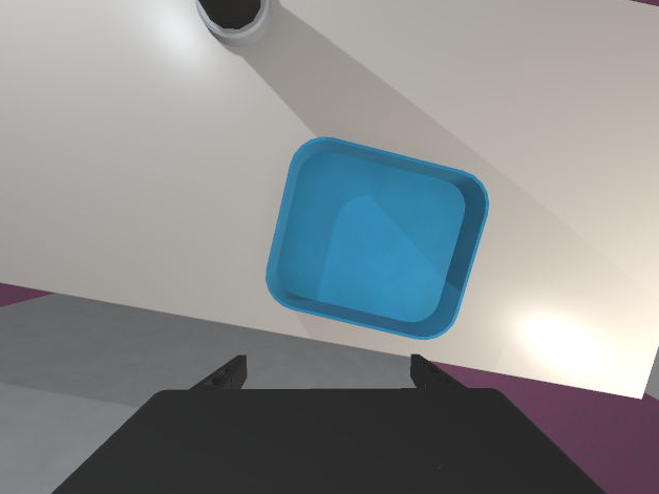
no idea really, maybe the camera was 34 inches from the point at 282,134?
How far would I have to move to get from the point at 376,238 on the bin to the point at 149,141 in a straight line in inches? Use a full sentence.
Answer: The 3D distance between the point at 376,238 on the bin and the point at 149,141 comes to 13.1 inches.
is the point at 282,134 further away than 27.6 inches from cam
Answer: nope
